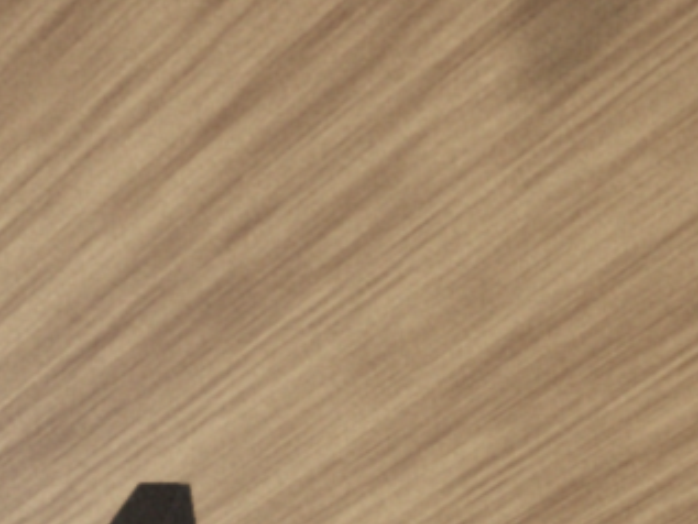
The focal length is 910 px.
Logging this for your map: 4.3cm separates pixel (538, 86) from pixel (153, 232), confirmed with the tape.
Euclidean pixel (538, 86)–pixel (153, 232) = 4.3cm
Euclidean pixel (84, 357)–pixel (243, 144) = 3.2cm
